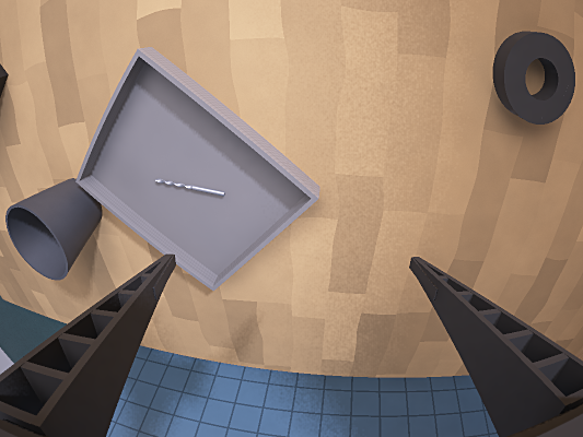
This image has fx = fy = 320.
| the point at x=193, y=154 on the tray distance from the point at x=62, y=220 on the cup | 0.136 meters |
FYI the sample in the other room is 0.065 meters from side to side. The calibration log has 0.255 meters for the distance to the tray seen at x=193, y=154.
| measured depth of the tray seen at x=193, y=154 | 0.255 meters |
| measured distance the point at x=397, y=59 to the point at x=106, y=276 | 0.399 meters |
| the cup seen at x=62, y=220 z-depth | 0.239 meters |
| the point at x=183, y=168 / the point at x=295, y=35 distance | 0.143 meters |
